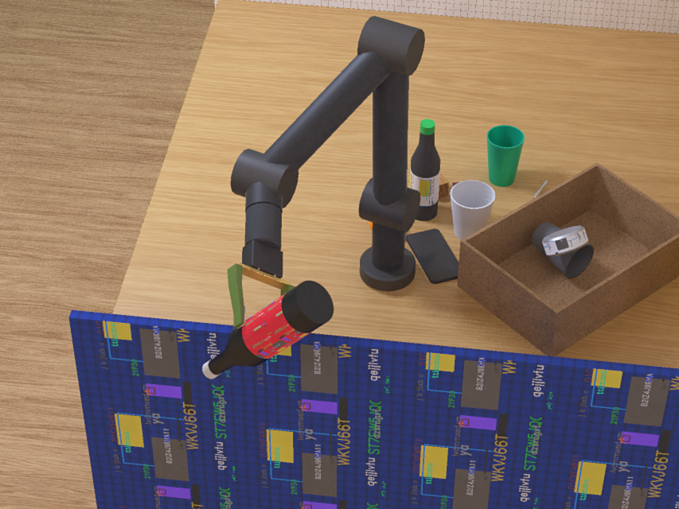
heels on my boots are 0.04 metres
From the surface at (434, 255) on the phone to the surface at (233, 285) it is 0.66 metres.
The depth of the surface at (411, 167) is 3.3 metres.
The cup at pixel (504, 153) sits 3.38 metres from the camera.
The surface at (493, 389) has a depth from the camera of 2.86 metres.
